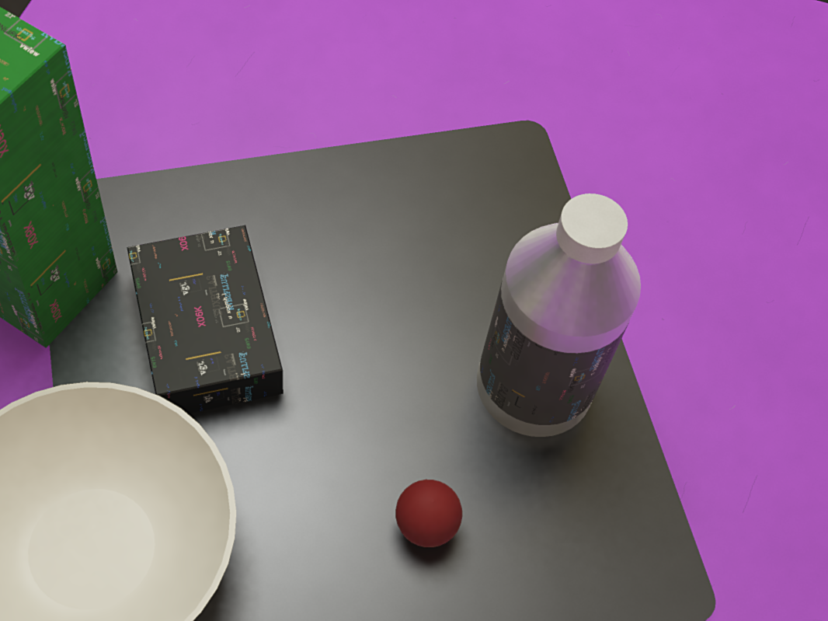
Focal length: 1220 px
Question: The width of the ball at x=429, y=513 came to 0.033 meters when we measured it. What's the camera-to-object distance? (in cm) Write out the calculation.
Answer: Real size = 3.3 cm, as given
Opposite edges: (395, 513), (461, 513)
Size in pixels = 461 - 395 = 66 px
Distance from the camera = focal length · real size / size in pixels = 1220 · 3.3 / 66 = 61.0 cm
